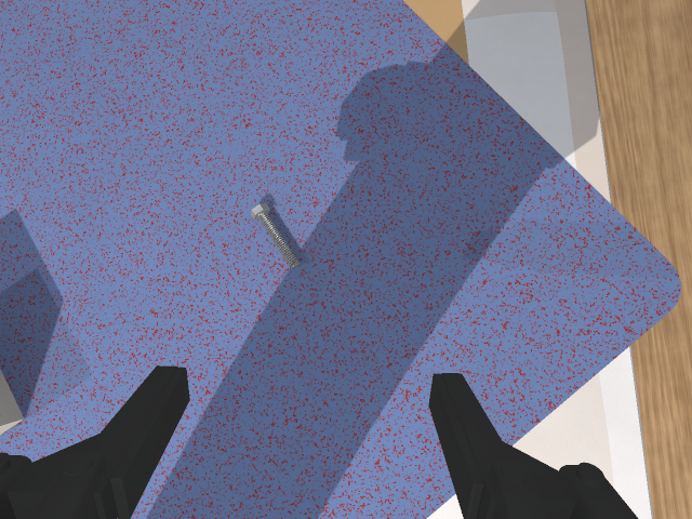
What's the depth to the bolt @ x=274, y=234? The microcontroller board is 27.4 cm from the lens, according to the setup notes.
22.1 cm

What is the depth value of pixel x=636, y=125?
80 cm

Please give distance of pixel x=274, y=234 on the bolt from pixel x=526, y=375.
15.2 cm

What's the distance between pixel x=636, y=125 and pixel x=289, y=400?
91.3 cm

